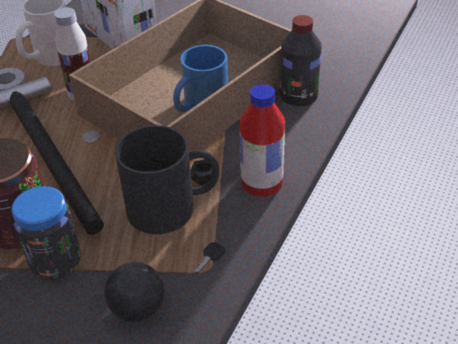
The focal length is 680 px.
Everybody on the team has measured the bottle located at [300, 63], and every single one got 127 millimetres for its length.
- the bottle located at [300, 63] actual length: 127 millimetres.
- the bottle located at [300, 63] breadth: 52 millimetres.
